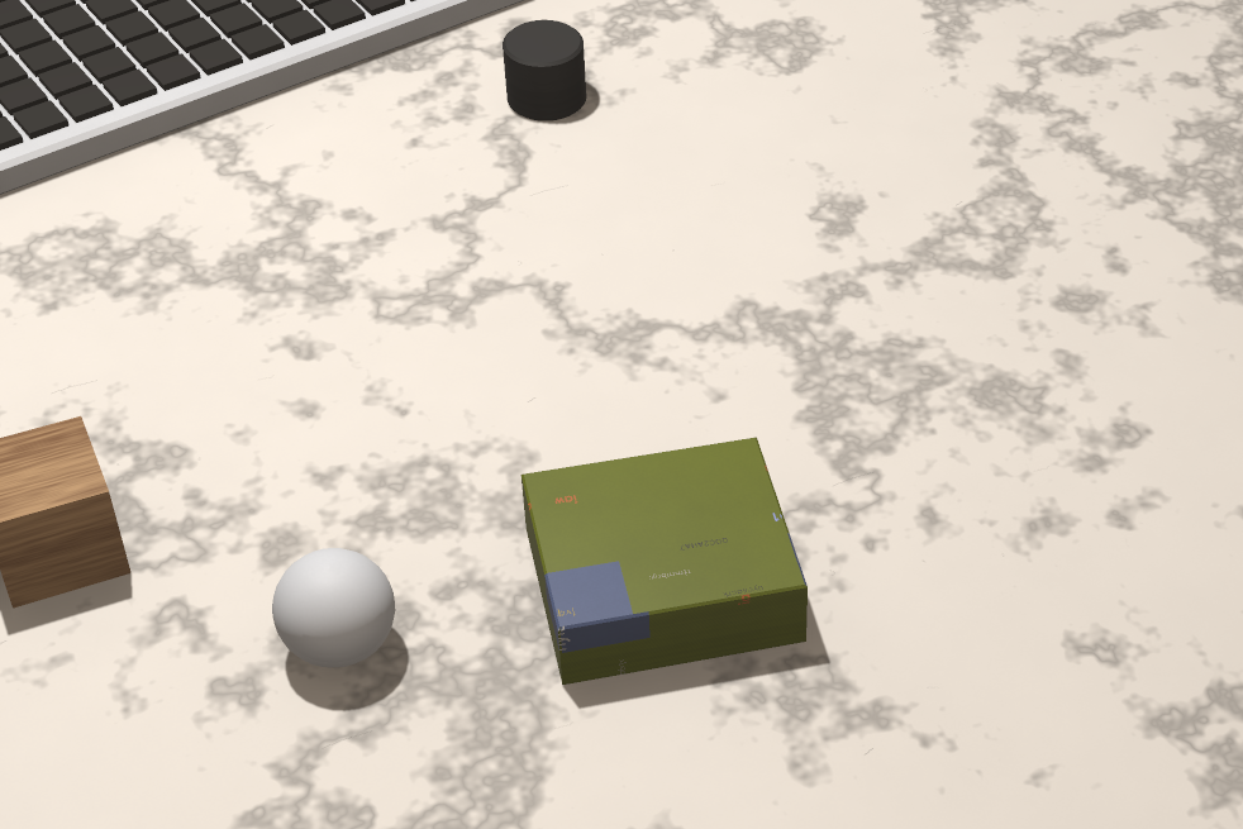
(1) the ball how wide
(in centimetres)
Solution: 3.7 cm
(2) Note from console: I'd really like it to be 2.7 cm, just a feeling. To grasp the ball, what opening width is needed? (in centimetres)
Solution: 3.7 cm
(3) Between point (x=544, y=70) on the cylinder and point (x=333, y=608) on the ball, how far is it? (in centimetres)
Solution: 30.4 cm
